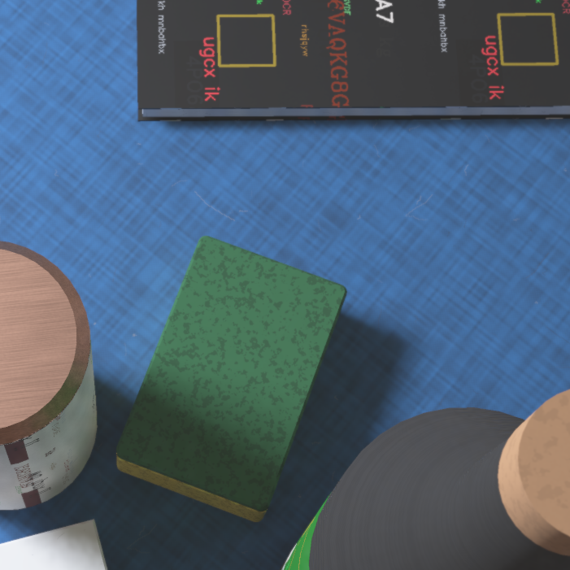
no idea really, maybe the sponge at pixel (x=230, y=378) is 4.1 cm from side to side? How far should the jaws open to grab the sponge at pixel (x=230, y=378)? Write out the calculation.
Depth ~ 58.8 cm
Endpoints: (154, 350), (305, 405)
Size in pixels = sqrt((305 - 154)**2 + (405 - 350)**2) = 161 px
Focal length ~ 1630 px
Actual size = depth * size in pixels / focal length = 58.8 * 161 / 1630 = 5.8 cm
